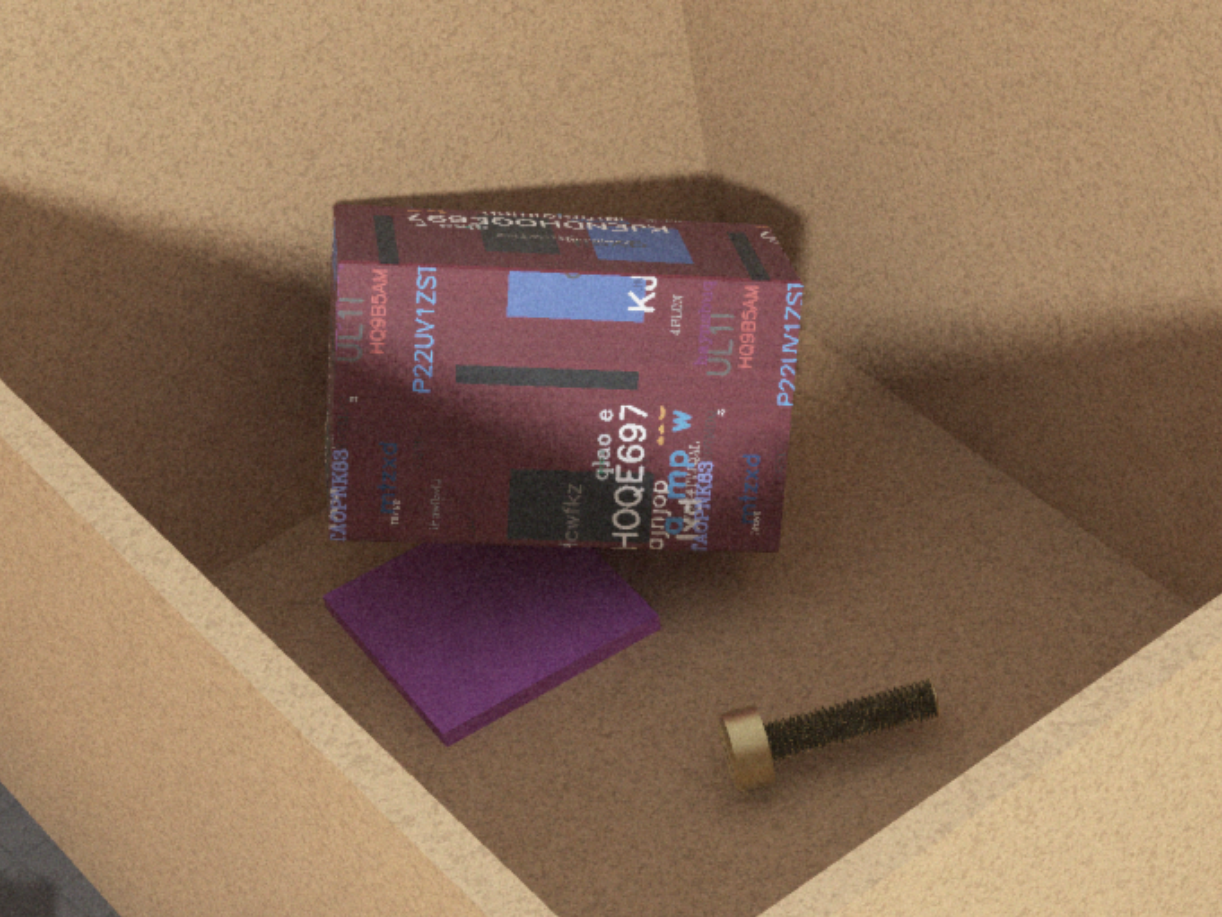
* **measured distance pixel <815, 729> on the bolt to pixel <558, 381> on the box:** 121 millimeters
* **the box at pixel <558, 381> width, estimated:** 130 millimeters
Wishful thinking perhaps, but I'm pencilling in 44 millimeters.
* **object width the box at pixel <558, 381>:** 130 millimeters
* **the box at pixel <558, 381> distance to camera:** 865 millimeters
